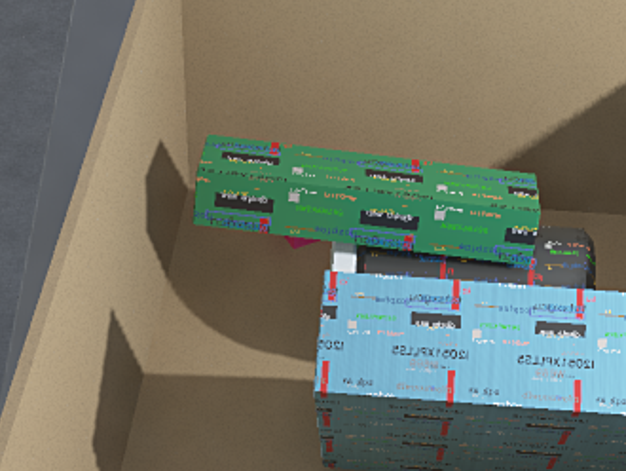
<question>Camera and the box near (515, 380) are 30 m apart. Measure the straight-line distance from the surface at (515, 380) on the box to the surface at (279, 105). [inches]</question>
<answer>13.7in</answer>
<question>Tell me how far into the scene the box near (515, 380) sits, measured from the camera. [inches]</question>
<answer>It looks closer to 30in, so I'd double-check that 30 m.</answer>
